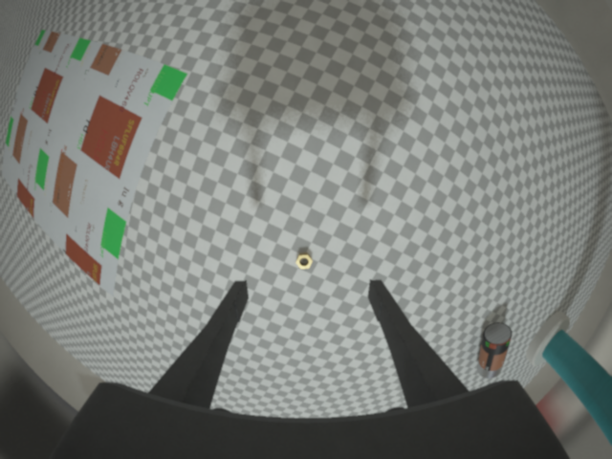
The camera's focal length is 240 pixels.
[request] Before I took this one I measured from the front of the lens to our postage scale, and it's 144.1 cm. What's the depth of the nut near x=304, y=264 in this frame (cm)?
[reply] approximately 16.4 cm
